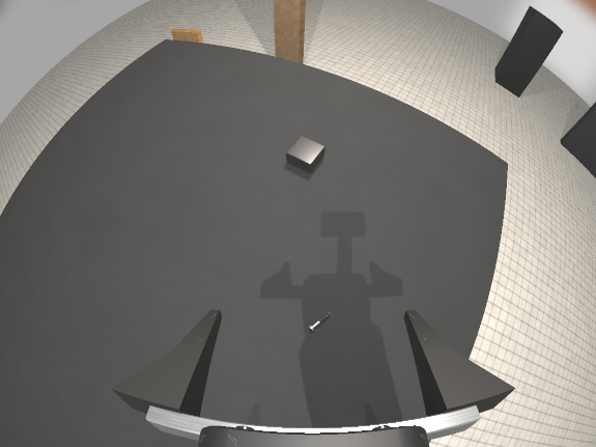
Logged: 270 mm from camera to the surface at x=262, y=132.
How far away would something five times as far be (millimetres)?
1350 mm
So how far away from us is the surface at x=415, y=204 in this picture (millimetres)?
about 232 mm
